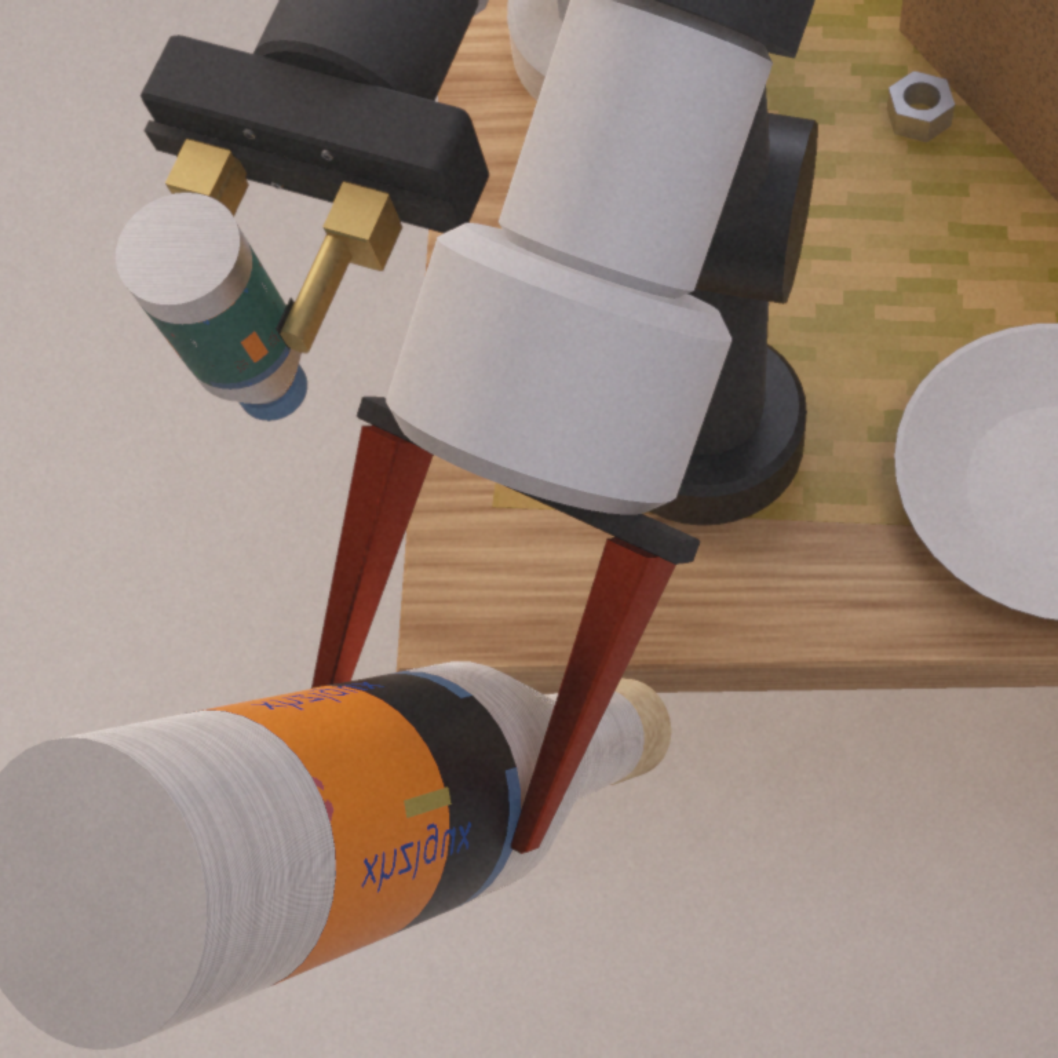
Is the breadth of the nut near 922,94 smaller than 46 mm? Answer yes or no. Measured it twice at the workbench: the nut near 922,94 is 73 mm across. no
